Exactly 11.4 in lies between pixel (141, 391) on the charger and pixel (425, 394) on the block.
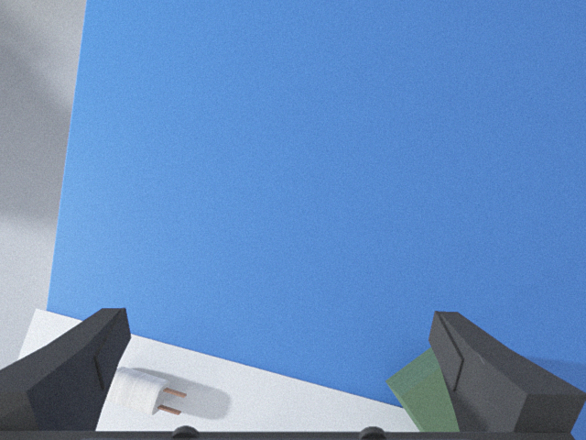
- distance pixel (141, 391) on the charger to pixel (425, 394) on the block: 11.4 in
